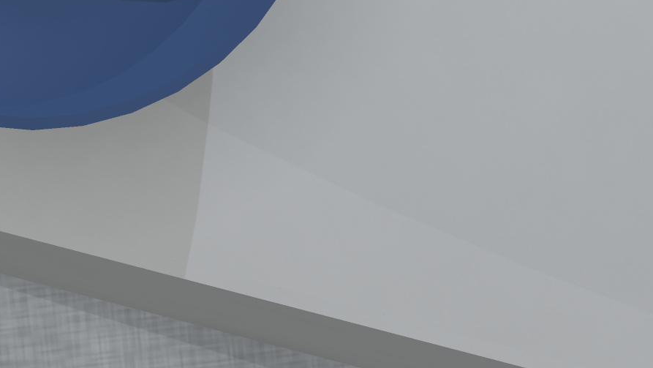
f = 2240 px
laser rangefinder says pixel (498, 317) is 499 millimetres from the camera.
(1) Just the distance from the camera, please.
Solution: 499 millimetres
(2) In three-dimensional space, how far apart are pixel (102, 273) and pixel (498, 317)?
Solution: 139 millimetres
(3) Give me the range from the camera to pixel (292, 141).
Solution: 505 millimetres
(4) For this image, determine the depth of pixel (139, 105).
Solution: 483 millimetres
